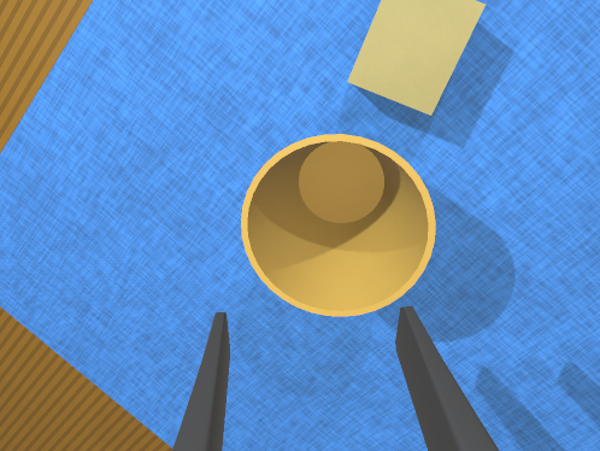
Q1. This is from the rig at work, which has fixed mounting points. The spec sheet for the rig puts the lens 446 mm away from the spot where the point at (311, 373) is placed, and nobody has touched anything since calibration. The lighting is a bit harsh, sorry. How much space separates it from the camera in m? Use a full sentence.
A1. Seen from the camera, the point at (311, 373) lies at a depth of 0.446 m.

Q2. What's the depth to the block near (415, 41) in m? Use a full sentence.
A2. Measured from the camera, the block near (415, 41) is 0.294 m away.

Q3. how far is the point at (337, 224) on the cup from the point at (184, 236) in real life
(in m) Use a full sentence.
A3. The Euclidean distance from the point at (337, 224) on the cup to the point at (184, 236) measures 0.143 m.

